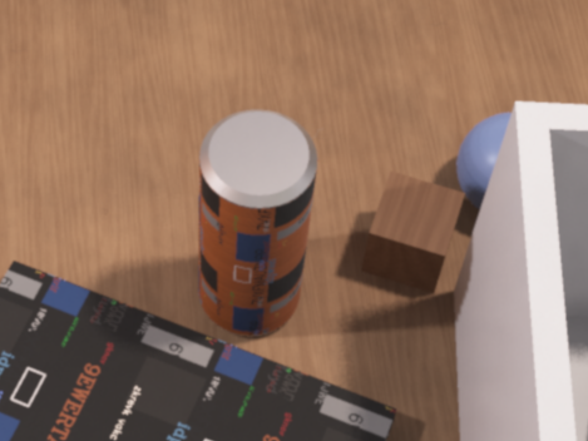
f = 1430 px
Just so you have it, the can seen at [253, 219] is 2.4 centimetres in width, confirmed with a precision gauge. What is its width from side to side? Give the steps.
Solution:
Real size ≈ 2.4 cm, as given
Answer: 2.4 cm
